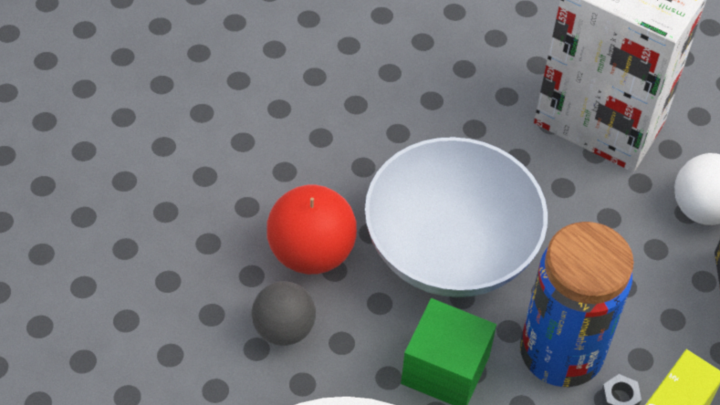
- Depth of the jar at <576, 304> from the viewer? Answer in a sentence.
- The camera is 1026 millimeters from the jar at <576, 304>.
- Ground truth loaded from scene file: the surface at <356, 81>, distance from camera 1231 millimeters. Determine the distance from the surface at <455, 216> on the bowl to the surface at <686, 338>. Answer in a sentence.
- I get 195 millimeters.
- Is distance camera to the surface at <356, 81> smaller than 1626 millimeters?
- Yes.
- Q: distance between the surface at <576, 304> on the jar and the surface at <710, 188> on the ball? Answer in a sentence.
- It comes to 197 millimeters.
